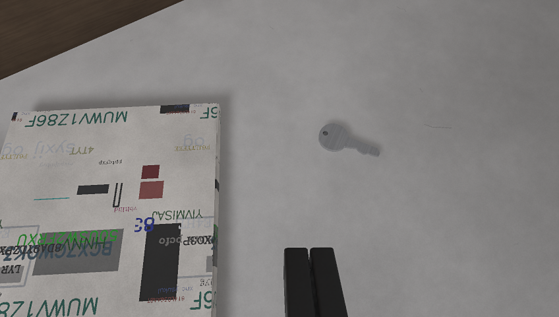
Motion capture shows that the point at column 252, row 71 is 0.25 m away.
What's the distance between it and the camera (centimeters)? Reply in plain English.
25 cm from the camera.

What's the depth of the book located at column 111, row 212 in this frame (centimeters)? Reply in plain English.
The depth is 19.7 cm.

